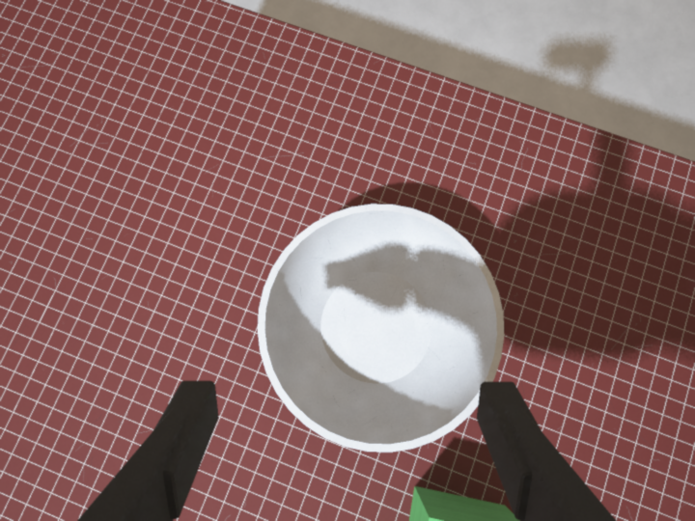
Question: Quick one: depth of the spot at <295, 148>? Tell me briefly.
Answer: Roughly 26 centimeters from the viewpoint.

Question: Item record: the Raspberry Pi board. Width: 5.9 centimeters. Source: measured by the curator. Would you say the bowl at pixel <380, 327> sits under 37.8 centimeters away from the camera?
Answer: Yep.

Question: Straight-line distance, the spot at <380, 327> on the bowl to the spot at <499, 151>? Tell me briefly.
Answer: Approximately 11.6 centimeters.

